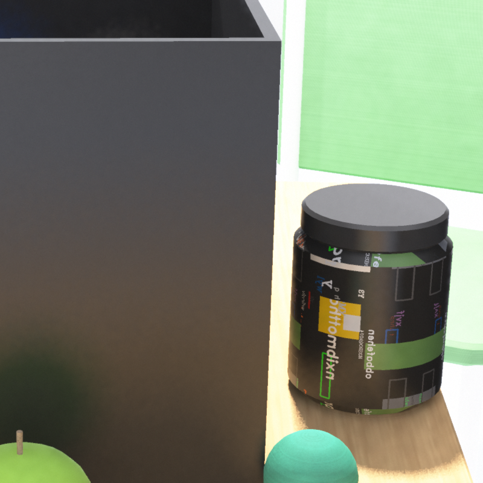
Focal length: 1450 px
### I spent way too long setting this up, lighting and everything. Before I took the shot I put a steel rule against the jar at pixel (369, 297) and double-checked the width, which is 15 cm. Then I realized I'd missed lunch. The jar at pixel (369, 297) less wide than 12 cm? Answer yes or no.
no

